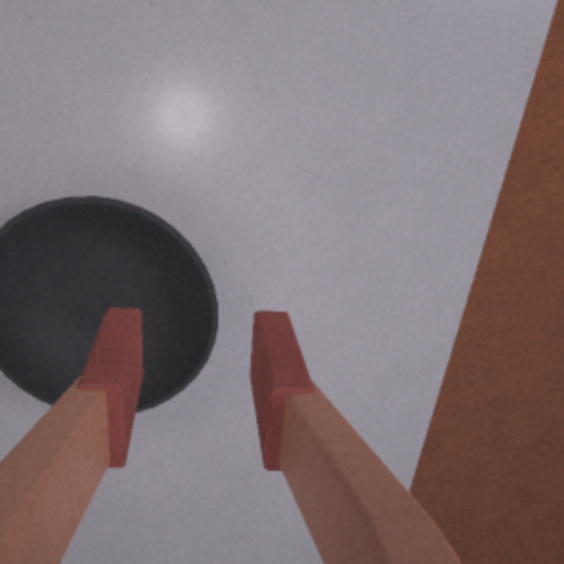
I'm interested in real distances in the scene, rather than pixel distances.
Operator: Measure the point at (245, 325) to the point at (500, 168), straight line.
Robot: Approximately 158 mm.
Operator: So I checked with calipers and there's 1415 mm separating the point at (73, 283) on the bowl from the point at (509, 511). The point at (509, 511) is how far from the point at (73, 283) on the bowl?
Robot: 1415 mm, as you mentioned.
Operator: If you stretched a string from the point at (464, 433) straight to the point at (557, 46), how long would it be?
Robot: It comes to 826 mm.
